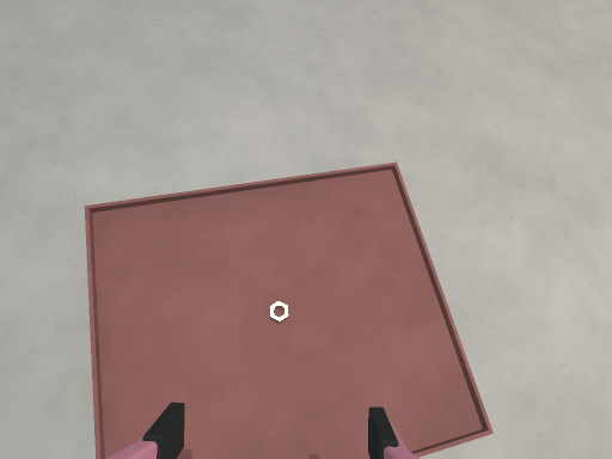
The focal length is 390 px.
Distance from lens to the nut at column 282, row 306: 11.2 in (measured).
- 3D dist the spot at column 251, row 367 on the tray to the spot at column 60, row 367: 5 in.
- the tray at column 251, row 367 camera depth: 10.7 in.
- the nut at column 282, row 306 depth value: 11.2 in.
